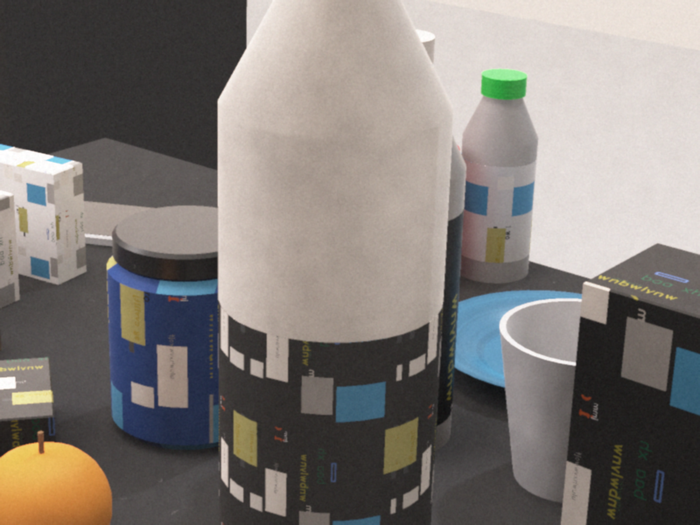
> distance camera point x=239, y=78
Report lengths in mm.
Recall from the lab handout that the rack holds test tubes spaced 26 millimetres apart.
541
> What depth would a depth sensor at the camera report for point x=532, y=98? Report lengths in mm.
4890
